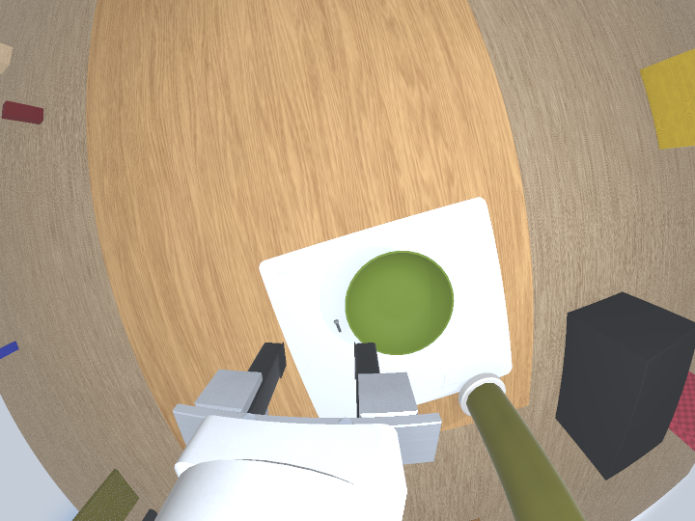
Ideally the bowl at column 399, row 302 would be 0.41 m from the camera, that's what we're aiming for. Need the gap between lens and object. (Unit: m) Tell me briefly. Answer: Looks like 0.46 m.
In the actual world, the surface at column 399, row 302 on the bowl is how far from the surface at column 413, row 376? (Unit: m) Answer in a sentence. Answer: My estimate is 0.14 m.
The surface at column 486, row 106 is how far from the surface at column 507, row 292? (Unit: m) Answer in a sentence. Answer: They're about 0.31 m apart.
